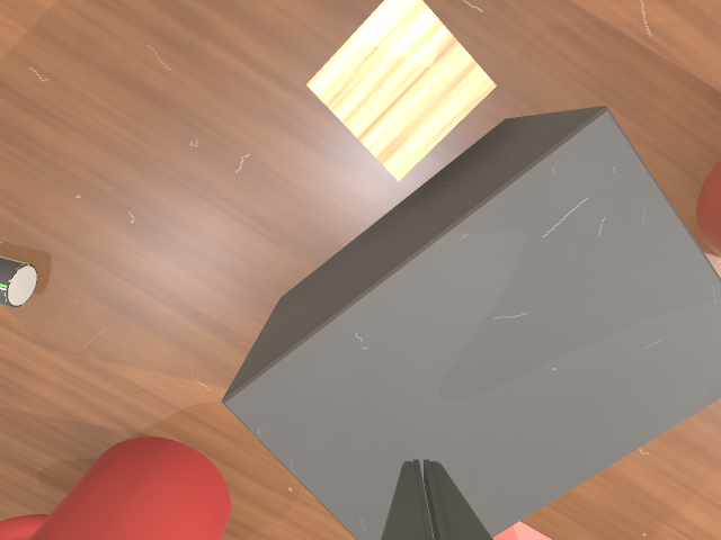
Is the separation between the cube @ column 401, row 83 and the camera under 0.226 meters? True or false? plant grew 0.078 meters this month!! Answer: True
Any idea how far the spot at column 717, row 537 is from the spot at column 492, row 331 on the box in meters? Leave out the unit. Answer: 0.21
